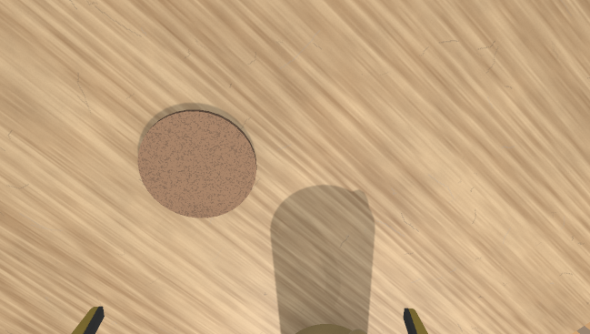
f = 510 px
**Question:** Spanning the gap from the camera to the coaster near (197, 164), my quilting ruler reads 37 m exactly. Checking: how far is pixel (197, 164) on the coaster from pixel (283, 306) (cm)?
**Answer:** 14.8 centimeters.

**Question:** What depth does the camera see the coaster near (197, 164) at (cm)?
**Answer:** That 37 m doesn't fit this picture. I'd estimate 36.8 centimeters.

